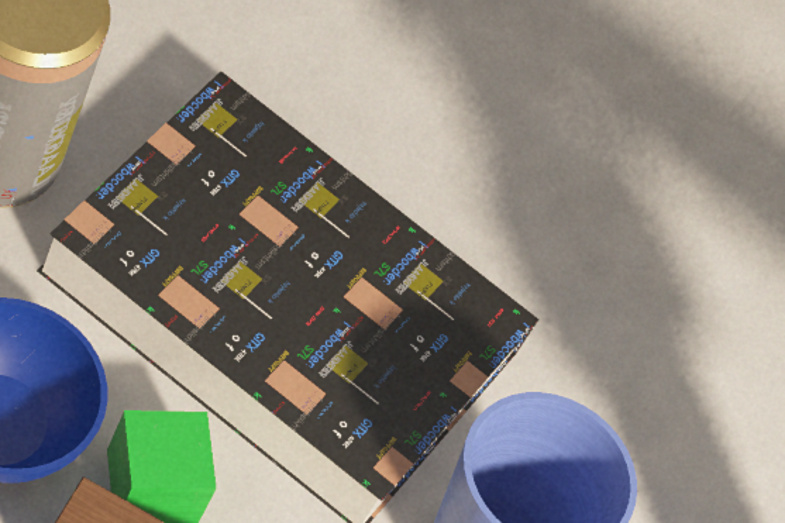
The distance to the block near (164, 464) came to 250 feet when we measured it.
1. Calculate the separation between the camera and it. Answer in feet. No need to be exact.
I think there's been a mix-up: it looks like 4 feet, not 250 feet.
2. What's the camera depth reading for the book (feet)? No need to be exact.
4 feet
